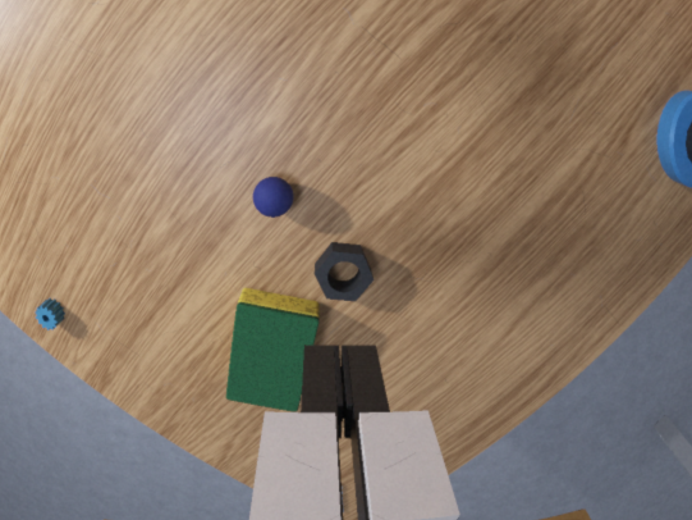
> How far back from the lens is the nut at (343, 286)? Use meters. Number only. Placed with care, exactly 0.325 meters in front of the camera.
0.325
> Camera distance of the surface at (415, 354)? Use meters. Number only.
0.366
